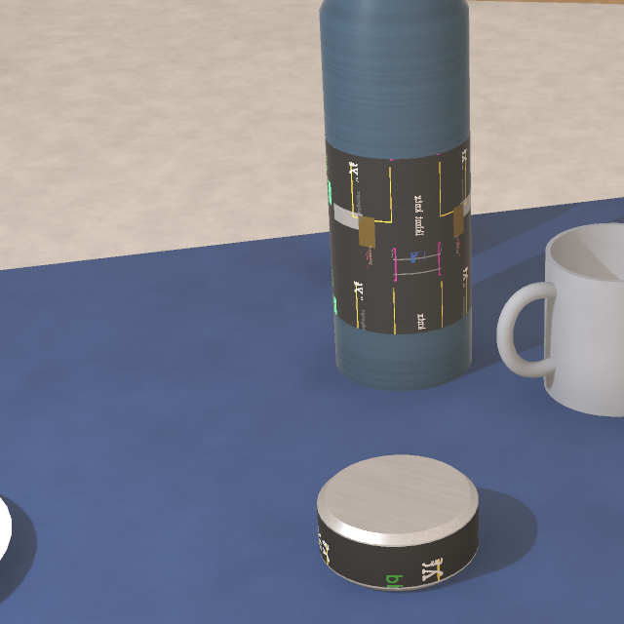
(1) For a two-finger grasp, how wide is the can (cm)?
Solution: 8.3
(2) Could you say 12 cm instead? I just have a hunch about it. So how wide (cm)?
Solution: 8.3
